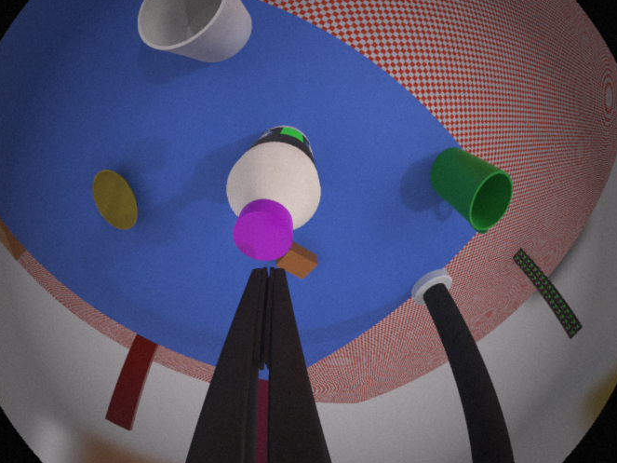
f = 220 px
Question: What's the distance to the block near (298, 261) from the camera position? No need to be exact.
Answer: about 31 cm

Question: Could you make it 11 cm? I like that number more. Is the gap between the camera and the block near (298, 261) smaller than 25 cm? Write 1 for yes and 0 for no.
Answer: 0

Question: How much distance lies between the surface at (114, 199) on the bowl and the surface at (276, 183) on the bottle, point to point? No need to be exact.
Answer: about 33 cm

